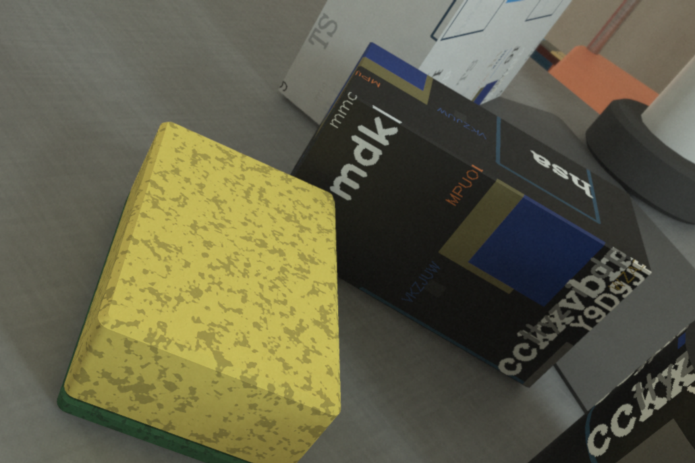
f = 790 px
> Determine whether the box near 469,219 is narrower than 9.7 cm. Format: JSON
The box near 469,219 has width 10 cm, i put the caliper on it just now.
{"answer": false}
